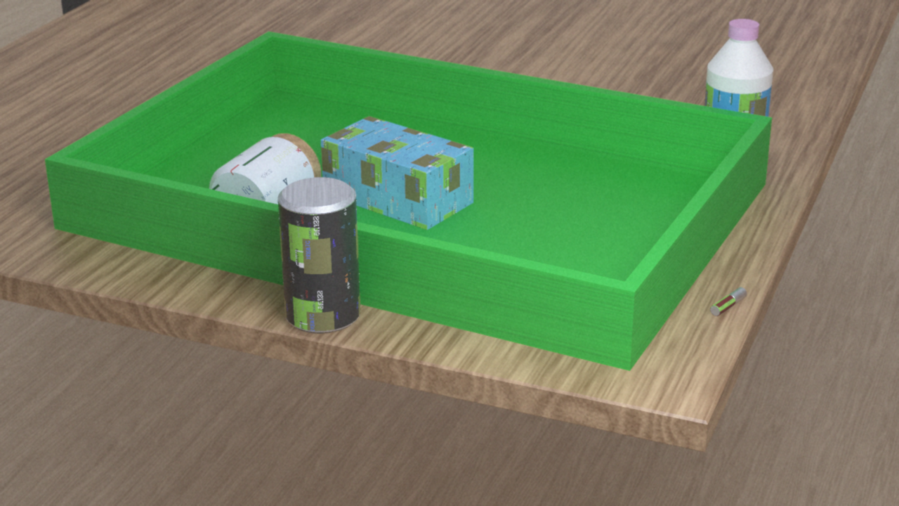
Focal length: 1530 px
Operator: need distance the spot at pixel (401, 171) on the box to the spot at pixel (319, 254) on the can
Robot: 0.22 m
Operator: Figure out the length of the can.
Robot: 0.13 m
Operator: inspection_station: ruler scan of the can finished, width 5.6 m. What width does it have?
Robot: Roughly 0.06 m. The 5.6 m figure must have the wrong number or unit.
